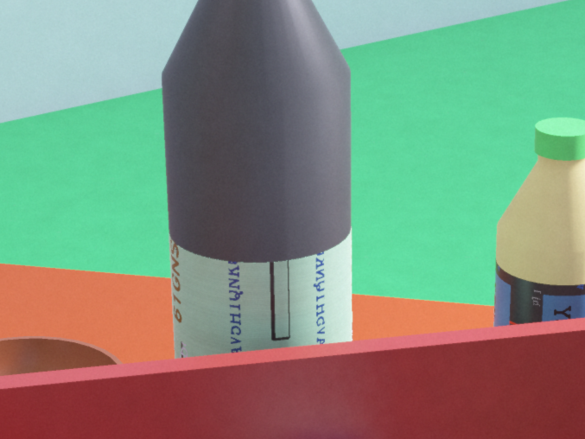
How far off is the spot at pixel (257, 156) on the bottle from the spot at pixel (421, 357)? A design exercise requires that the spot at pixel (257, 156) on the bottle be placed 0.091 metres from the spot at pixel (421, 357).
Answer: 0.119 metres
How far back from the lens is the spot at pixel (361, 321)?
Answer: 1.065 metres
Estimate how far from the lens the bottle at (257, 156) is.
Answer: 0.742 metres
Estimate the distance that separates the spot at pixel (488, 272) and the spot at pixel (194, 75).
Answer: 2.048 metres
